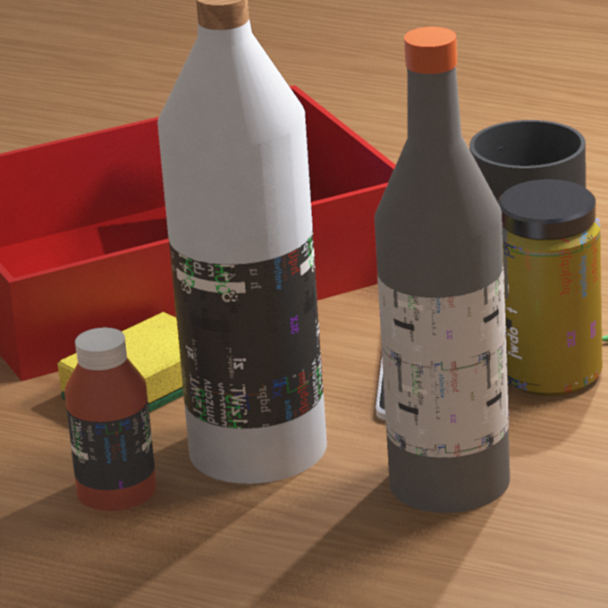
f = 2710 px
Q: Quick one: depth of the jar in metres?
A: 1.76 m.
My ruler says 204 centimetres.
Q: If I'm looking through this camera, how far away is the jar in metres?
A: 2.04 m.
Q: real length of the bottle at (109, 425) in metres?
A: 0.13 m.
